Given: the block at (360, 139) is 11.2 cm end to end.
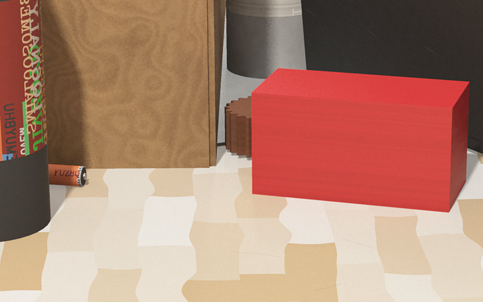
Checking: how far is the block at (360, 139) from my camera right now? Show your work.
Actual size ≈ 11.2 cm (your figure)
Opposite edges: (252, 132), (466, 147)
Size in the image = √((466 - 252)² + (147 - 132)²) = 215 px
Focal length ≈ 1660 px
Depth = focal length · actual size / size in the image = 1660 · 11.2 / 215 = 86.5 cm
